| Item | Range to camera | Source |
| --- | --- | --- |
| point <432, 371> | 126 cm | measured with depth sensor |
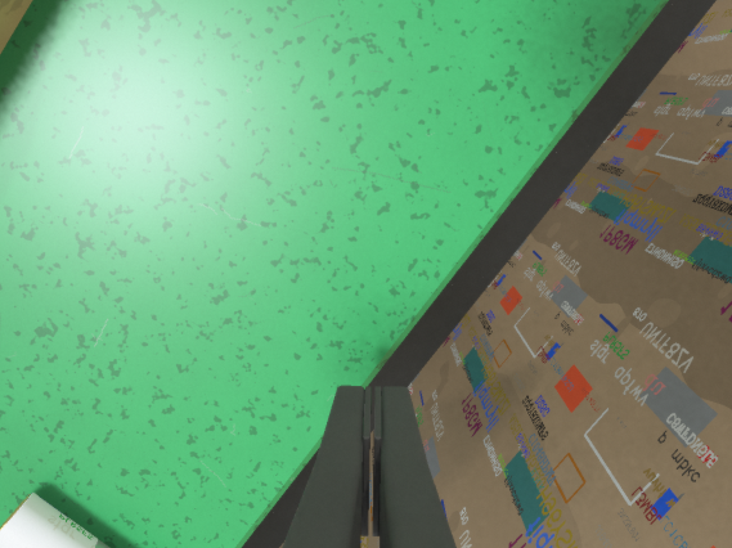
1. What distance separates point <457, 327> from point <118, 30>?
114.6 cm
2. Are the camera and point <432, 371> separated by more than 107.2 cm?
yes
